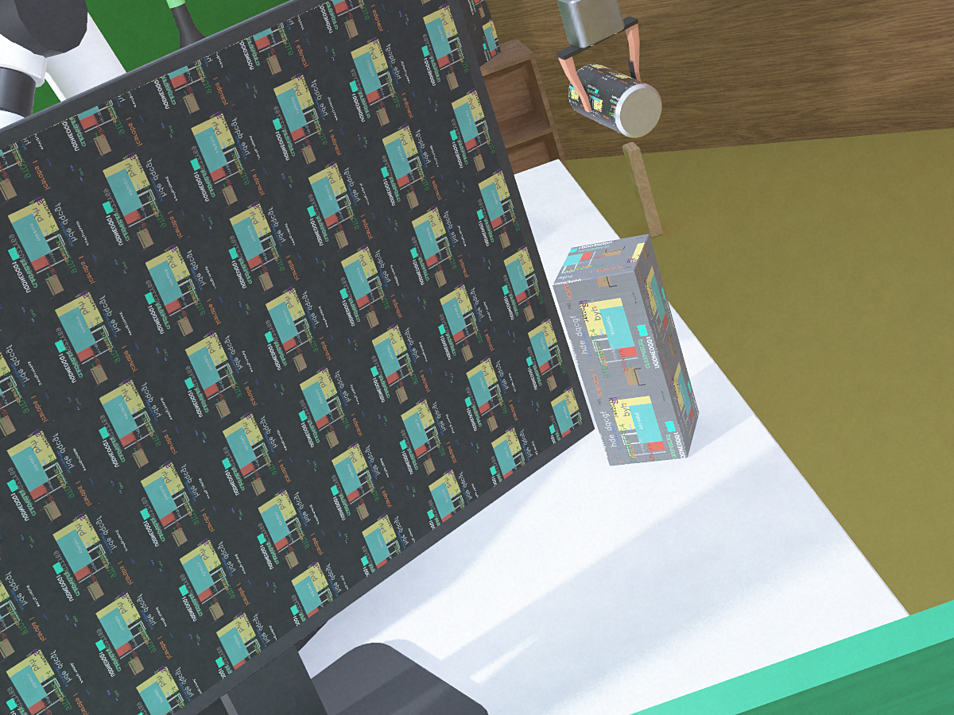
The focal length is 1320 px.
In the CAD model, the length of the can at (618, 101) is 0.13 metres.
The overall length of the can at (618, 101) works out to 0.13 metres.
